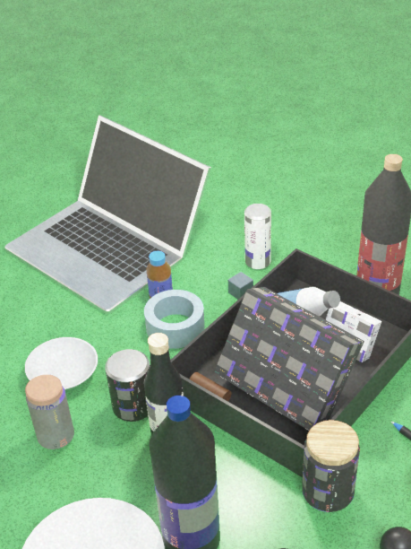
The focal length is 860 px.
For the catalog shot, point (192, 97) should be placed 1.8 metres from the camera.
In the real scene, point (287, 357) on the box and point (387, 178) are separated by 0.37 metres, point to point.
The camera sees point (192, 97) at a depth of 2.32 metres.
